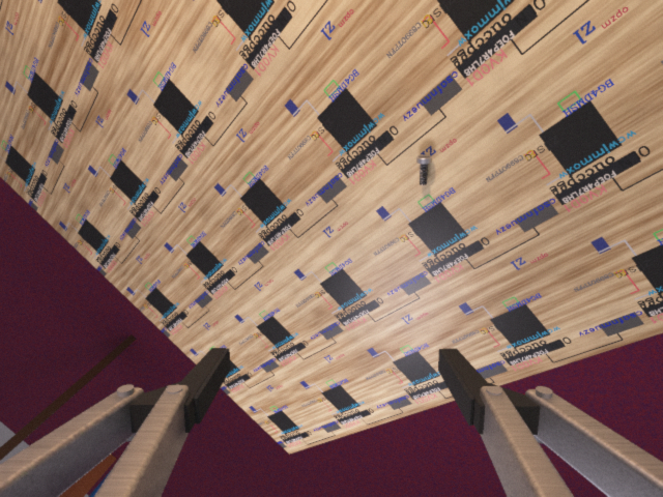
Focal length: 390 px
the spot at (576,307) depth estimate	41cm.
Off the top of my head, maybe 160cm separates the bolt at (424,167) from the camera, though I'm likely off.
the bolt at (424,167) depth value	38cm.
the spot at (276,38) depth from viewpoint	38cm.
